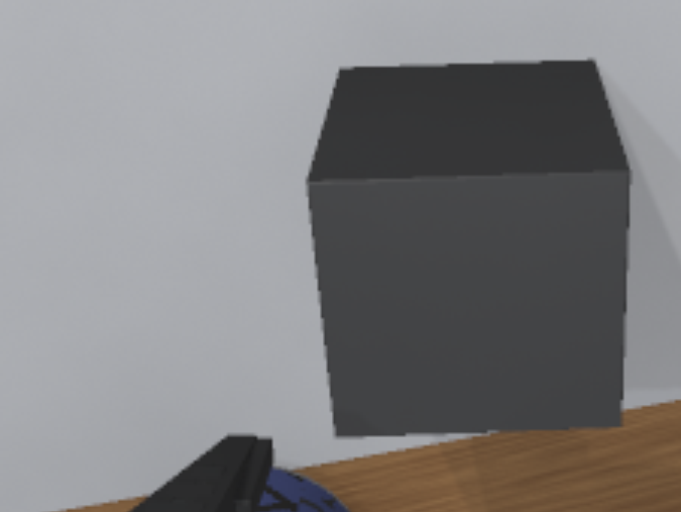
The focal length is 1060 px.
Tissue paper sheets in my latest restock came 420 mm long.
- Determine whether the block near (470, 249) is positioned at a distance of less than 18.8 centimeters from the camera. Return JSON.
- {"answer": true}
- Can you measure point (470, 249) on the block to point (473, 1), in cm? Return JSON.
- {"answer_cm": 5.5}
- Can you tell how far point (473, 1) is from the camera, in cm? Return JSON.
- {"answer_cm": 19.2}
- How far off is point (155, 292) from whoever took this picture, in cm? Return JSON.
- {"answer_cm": 23.2}
